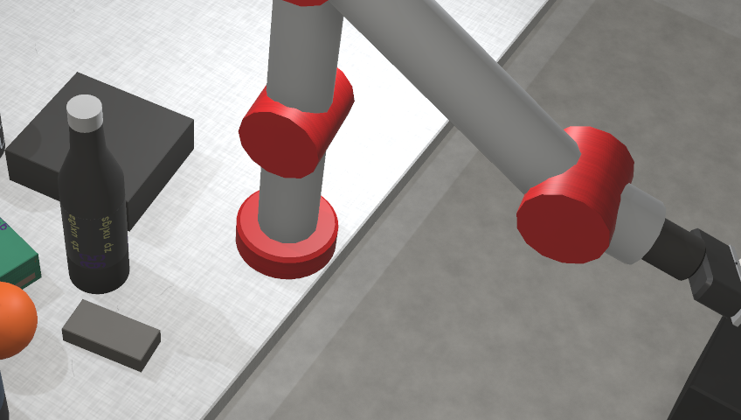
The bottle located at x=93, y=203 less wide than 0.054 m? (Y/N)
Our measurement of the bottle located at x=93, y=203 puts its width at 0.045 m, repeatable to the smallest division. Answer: Y.
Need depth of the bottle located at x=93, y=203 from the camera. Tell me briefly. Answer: 0.866 m.
